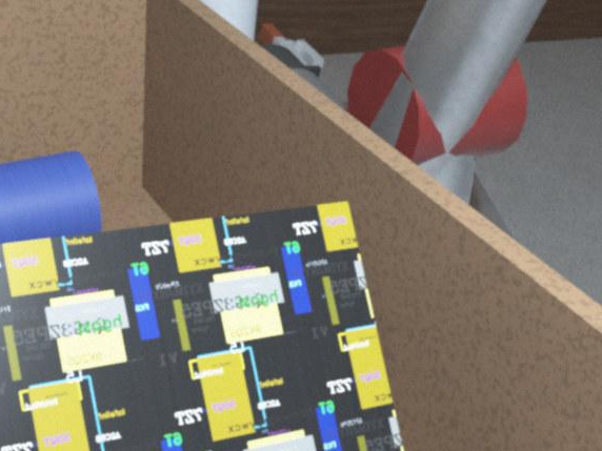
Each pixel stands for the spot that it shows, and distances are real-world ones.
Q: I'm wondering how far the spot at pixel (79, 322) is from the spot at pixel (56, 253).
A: Just about 2.7 cm.
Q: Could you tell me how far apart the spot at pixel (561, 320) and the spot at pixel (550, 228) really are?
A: They're about 247 cm apart.
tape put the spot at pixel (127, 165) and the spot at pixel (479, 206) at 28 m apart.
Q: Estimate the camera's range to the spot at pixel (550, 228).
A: Depth: 296.1 cm.
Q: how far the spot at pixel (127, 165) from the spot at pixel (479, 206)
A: Roughly 27.6 cm. The 28 m figure must have the wrong number or unit.
